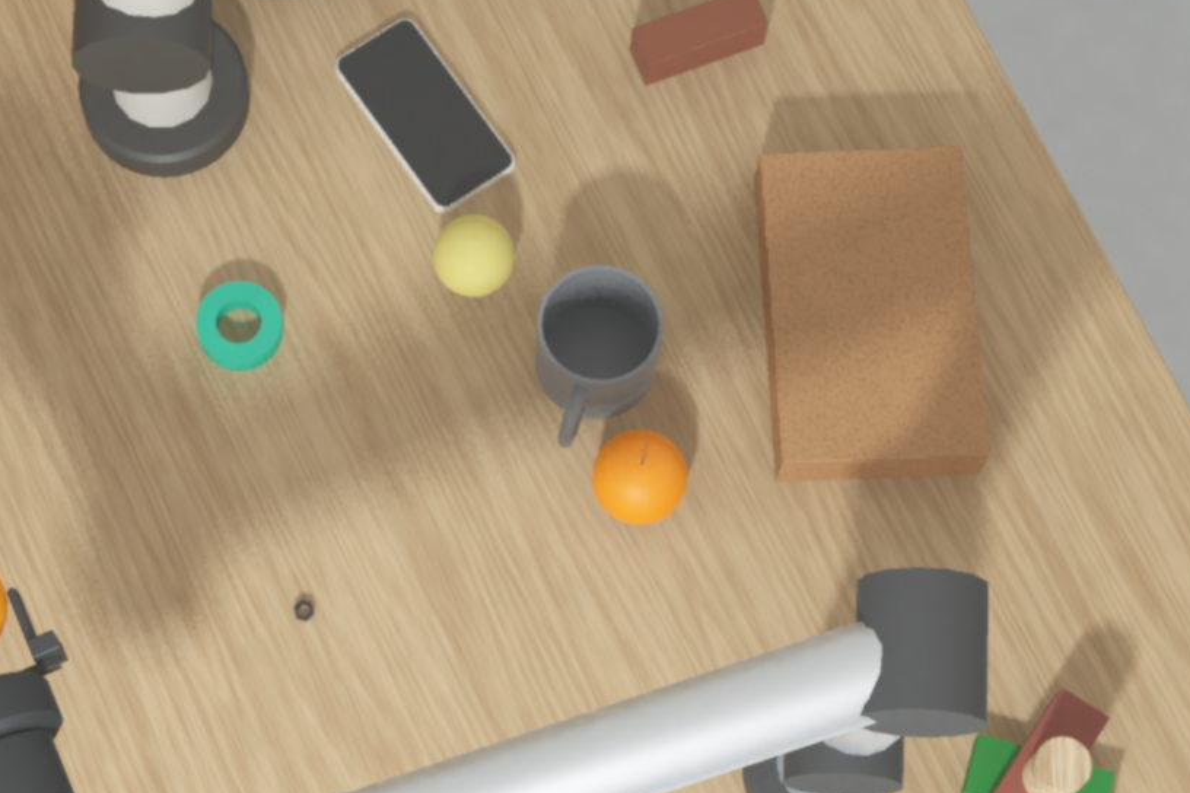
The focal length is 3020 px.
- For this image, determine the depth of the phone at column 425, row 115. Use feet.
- 7 feet
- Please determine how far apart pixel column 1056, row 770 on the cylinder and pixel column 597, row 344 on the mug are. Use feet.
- 1.4 feet
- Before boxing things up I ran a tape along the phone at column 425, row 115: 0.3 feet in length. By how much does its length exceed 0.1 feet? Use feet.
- 0.2 feet
